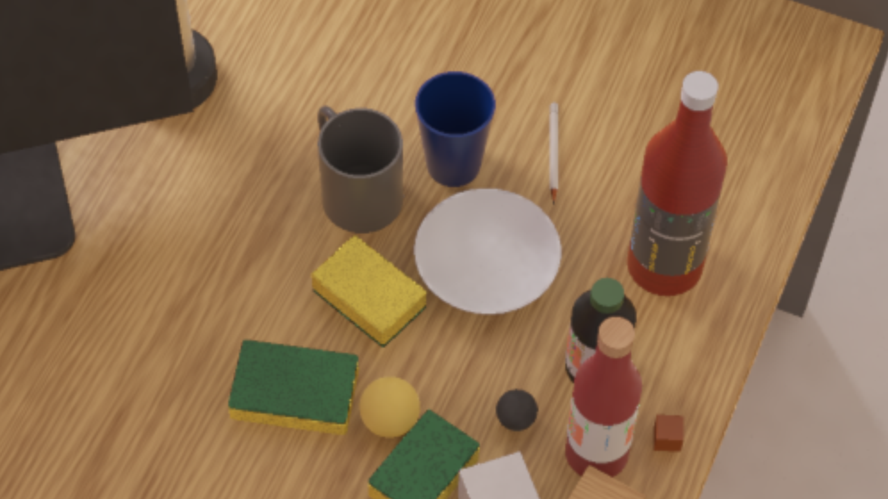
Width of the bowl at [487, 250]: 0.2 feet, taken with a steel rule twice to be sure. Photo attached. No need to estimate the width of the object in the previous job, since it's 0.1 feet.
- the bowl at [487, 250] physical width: 0.2 feet
